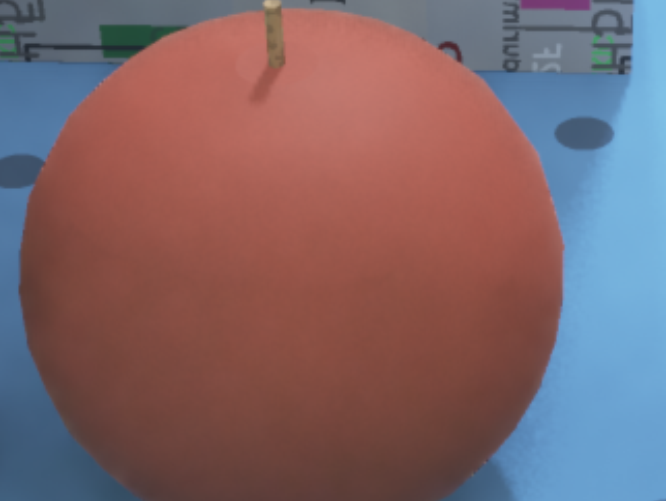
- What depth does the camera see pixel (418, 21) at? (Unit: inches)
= 19.3
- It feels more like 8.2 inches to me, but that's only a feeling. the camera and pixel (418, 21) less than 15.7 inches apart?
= no
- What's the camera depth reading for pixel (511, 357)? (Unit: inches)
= 14.2
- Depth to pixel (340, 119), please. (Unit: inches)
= 13.8
